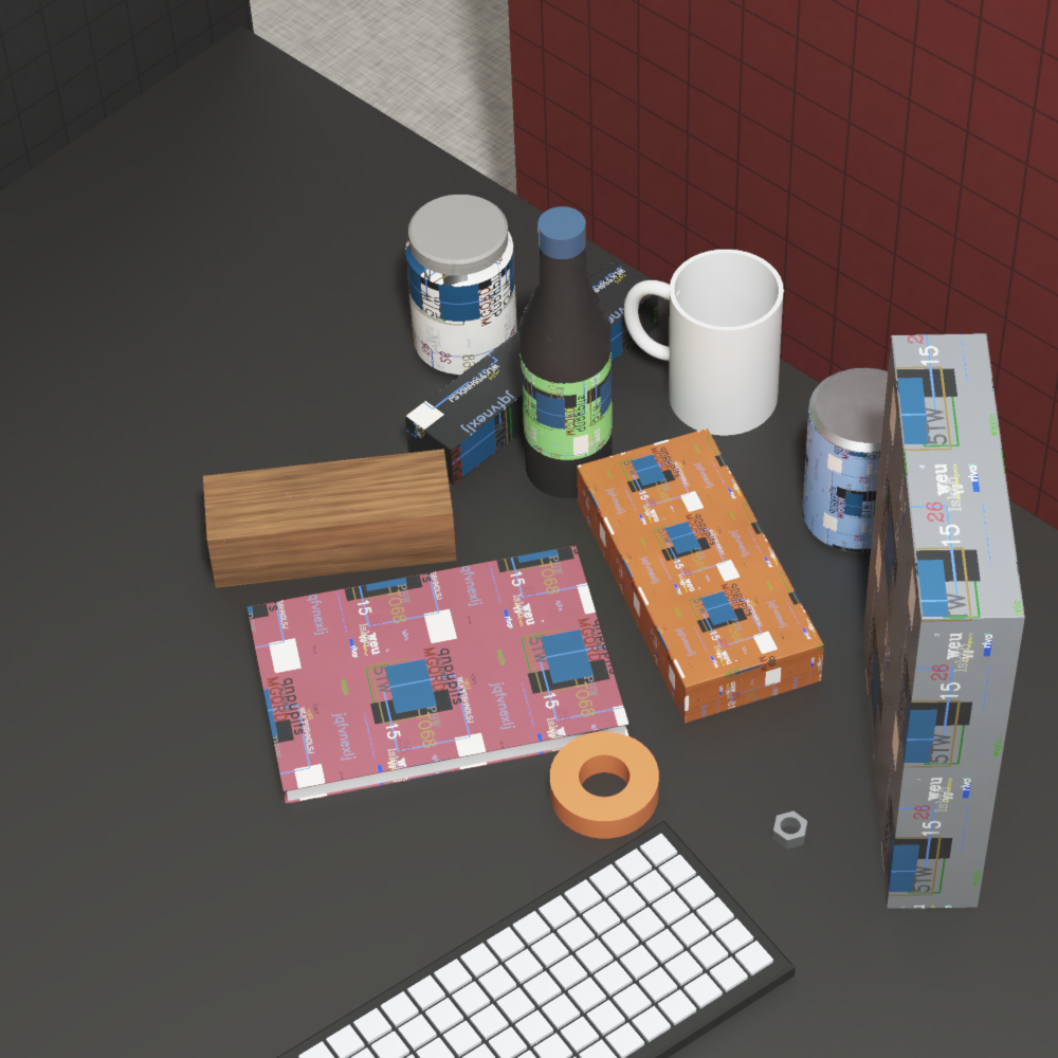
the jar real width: 0.07 m
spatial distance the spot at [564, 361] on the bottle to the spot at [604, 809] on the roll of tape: 0.3 m
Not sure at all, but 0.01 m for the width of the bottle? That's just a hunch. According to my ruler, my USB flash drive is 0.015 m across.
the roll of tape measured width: 0.07 m
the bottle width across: 0.06 m
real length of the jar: 0.12 m
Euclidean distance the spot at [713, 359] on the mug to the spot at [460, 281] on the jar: 0.18 m
